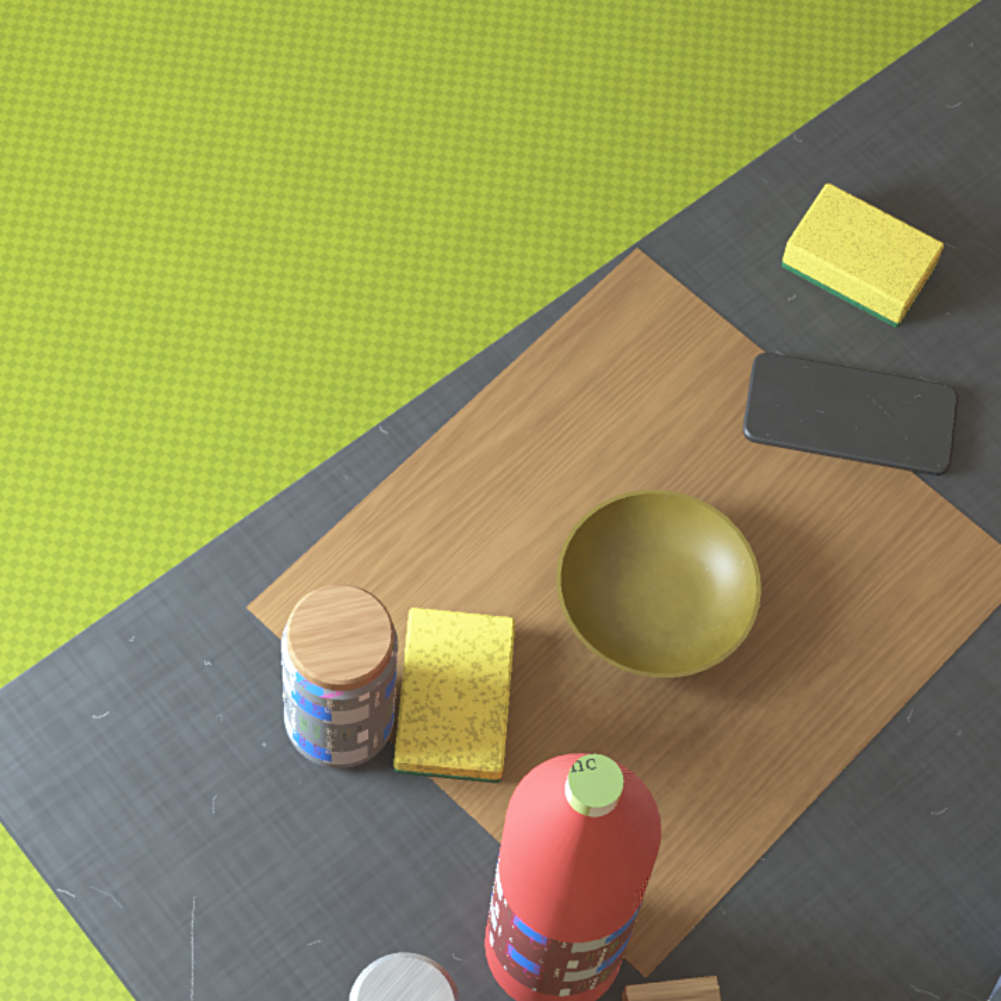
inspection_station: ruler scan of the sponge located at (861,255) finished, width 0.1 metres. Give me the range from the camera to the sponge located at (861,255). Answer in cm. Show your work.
Real span = 10.0 cm (given)
Opposite edges: (800, 221), (922, 287)
Span in pixels = sqrt((922 - 800)^2 + (287 - 221)^2) = 139 px
Focal length: about 2780 px
Depth = focal length * real span / span in pixels = 2780 * 10.0 / 139 = 200.0 cm
